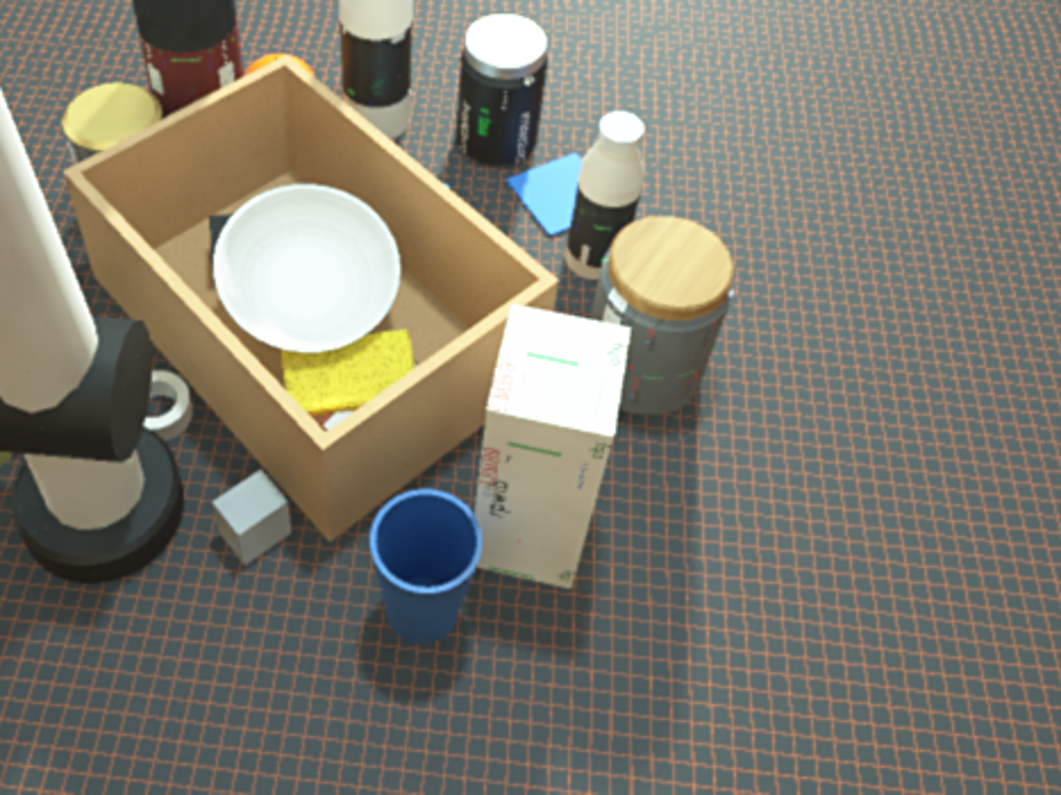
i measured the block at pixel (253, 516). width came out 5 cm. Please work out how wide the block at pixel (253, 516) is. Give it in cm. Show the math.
Real size = 5.0 cm (as stated)
There's nothing to calculate: the width is 5.0 cm.
